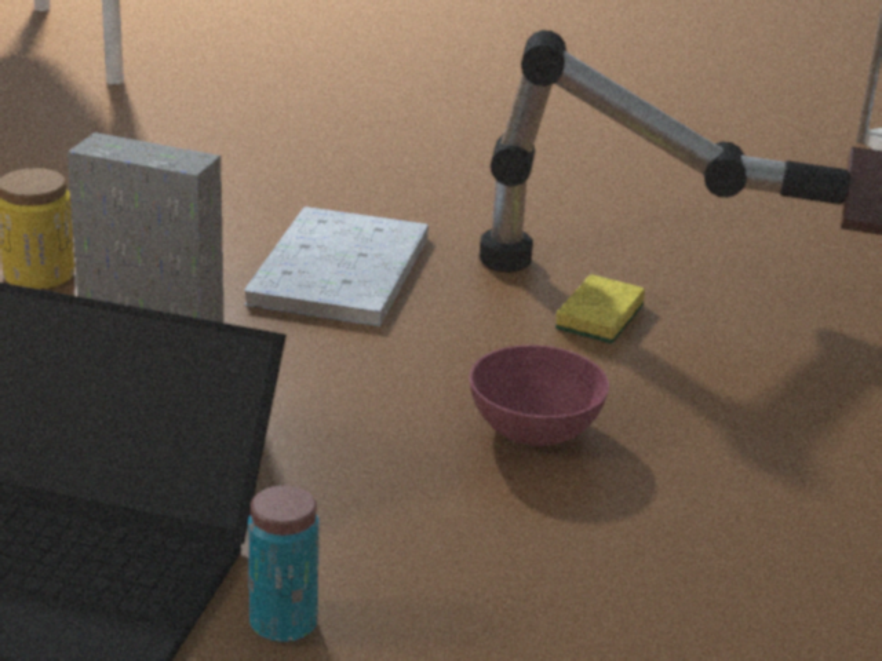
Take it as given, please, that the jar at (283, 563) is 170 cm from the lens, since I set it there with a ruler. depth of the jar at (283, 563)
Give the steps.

Distance from the camera ~ 170.0 cm (given)
There's nothing to calculate: the depth is 170.0 cm.
